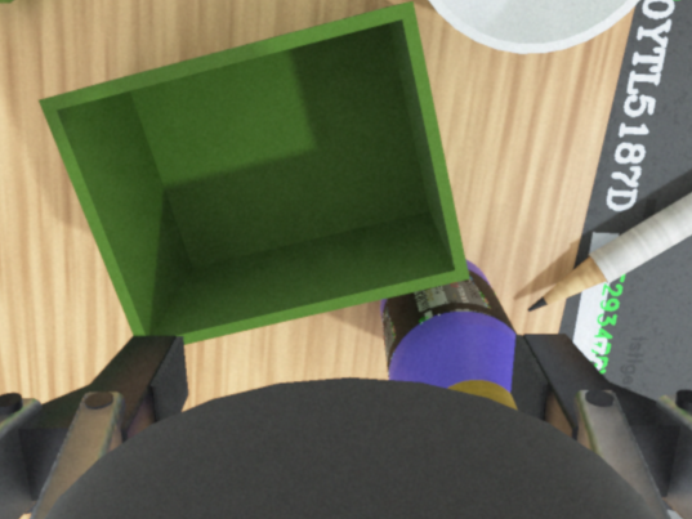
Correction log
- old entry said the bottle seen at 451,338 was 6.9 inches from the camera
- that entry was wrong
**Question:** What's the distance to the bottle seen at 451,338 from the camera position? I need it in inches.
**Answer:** 8.6

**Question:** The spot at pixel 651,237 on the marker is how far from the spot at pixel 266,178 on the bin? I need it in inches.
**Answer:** 6.3

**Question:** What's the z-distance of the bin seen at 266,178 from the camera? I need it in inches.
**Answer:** 10.8

